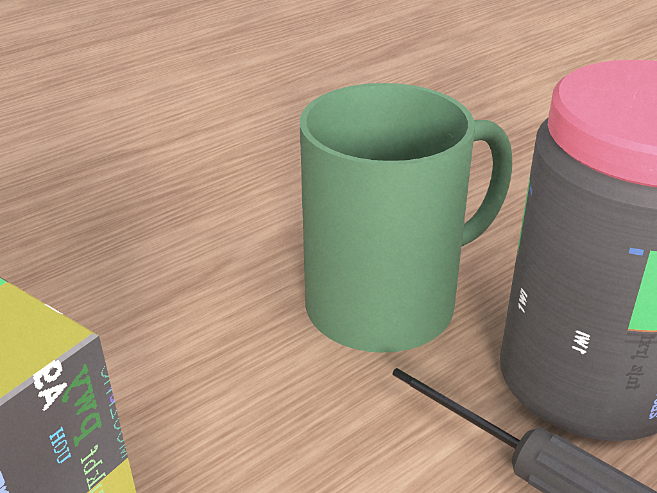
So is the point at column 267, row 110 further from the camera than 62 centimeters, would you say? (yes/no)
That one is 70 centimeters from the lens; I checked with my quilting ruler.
yes
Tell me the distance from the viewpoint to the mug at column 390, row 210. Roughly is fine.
40 centimeters
